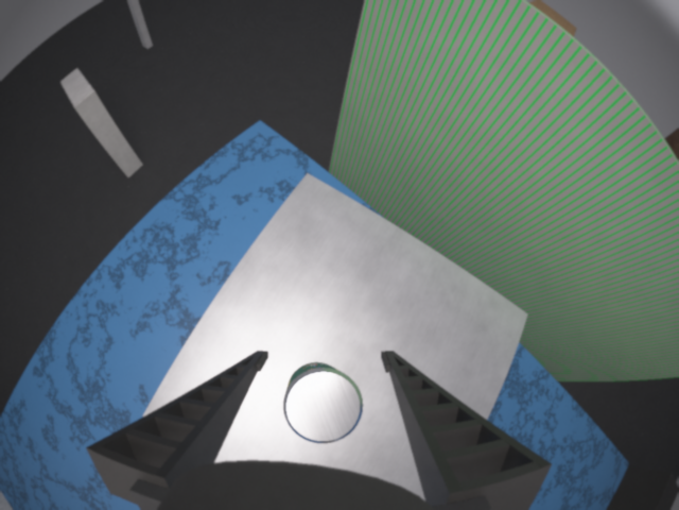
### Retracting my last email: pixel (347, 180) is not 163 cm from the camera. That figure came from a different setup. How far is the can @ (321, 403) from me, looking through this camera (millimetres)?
240mm

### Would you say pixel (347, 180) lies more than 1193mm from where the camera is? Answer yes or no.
No

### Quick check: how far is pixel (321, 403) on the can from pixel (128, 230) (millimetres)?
1266mm

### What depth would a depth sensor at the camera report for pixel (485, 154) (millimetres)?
505mm

